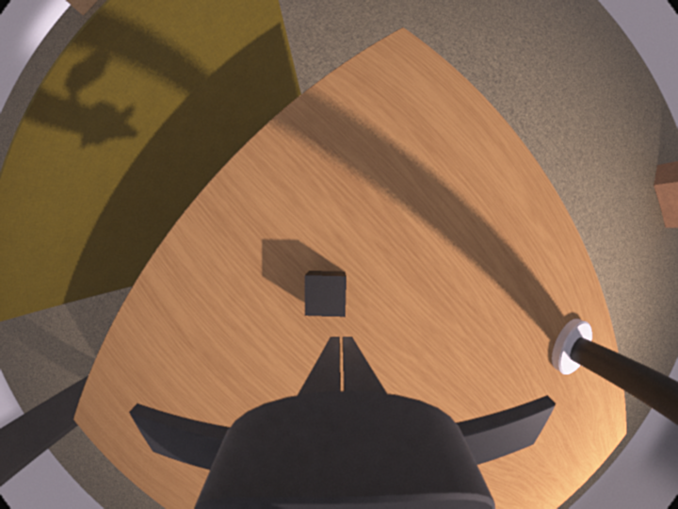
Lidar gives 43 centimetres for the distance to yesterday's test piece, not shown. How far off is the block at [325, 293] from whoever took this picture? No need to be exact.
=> Approx. 23 centimetres.
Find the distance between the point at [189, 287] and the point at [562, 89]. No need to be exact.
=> Approx. 185 centimetres.
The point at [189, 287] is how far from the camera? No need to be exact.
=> Approx. 27 centimetres.
